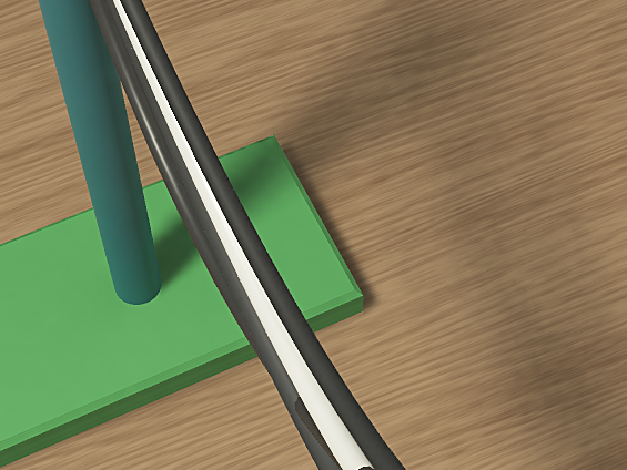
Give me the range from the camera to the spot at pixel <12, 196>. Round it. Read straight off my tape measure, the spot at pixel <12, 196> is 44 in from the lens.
44 in

